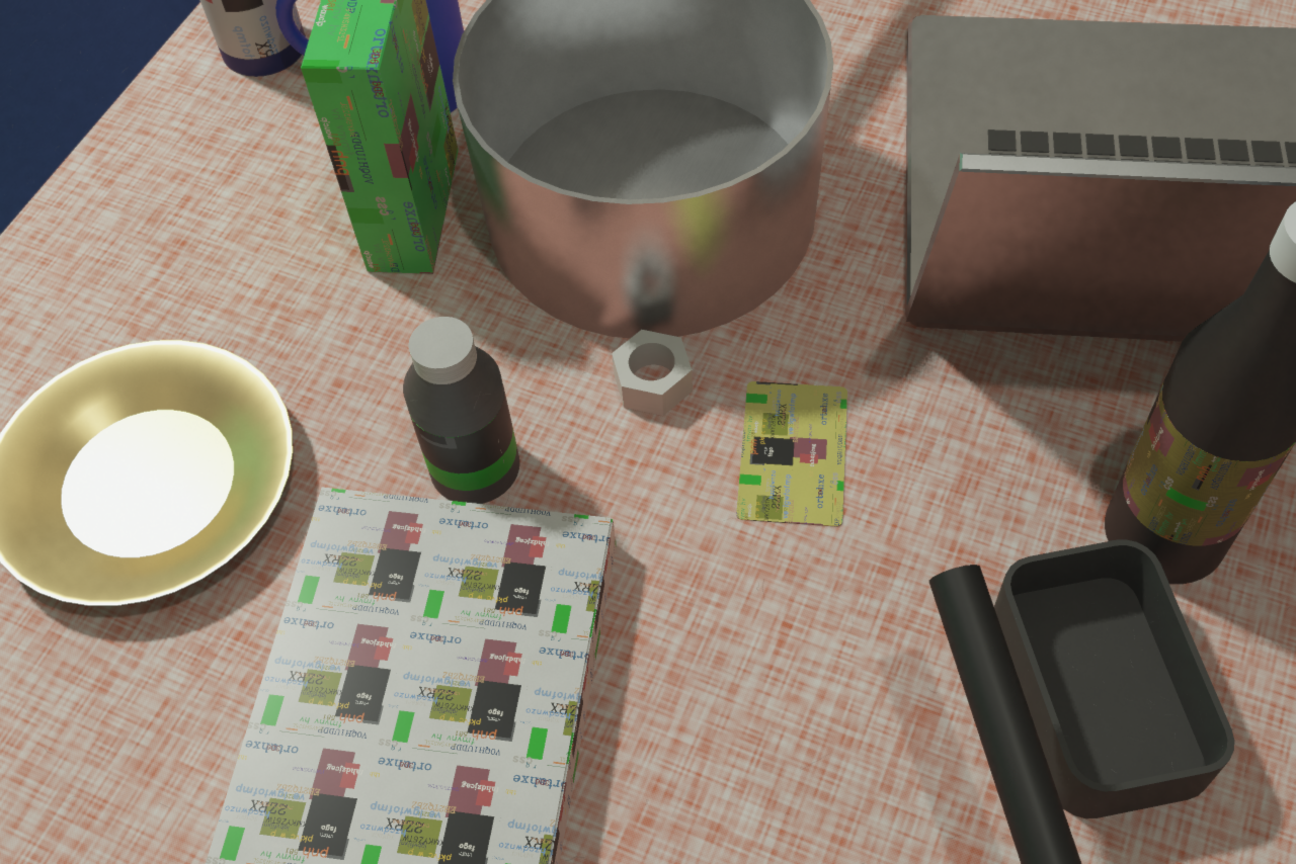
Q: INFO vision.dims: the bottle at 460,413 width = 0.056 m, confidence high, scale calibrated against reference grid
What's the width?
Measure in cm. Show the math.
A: Real size ≈ 5.6 cm (as stated)
Answer: 5.6 cm
